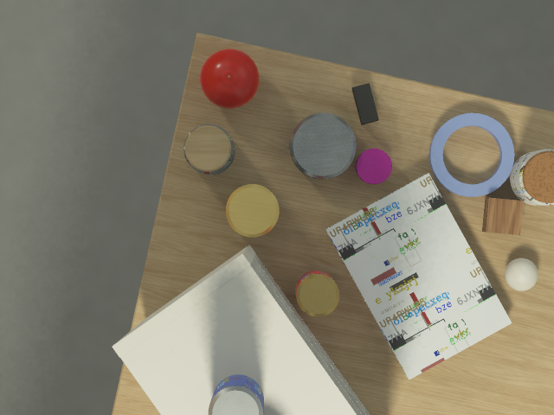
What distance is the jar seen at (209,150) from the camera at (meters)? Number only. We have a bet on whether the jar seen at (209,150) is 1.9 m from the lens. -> 2.35
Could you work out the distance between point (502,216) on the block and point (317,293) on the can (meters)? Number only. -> 0.27
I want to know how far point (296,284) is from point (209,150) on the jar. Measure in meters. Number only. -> 0.23
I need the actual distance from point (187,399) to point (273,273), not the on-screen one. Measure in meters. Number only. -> 0.52
